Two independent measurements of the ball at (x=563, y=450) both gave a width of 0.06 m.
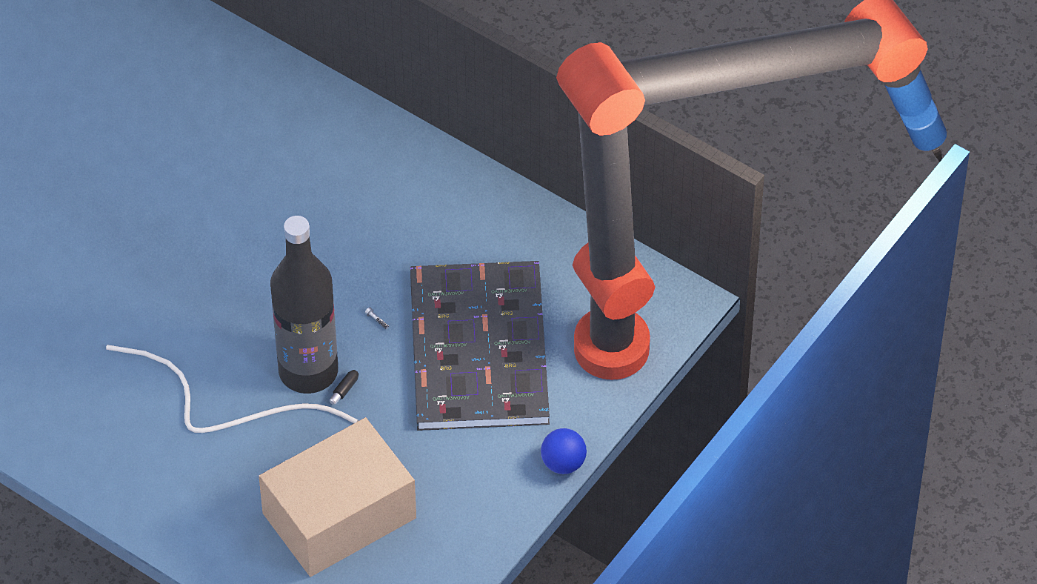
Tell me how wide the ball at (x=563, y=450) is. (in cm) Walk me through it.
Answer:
Actual span = 6.0 cm (as stated)
There's nothing to calculate: the width is 6.0 cm.
